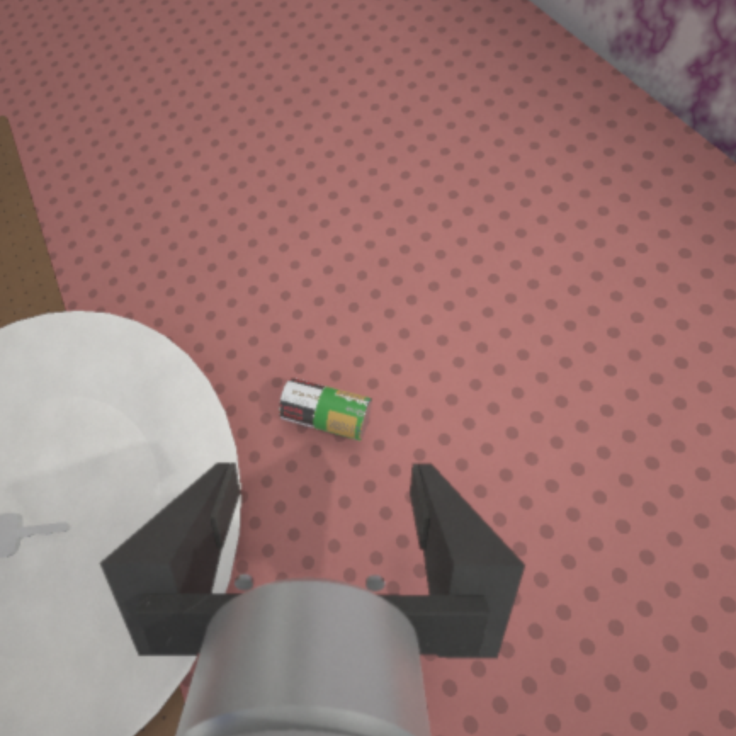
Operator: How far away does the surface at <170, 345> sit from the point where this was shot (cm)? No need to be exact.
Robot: 26
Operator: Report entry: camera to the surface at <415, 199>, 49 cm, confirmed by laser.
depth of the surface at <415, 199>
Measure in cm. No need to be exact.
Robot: 49
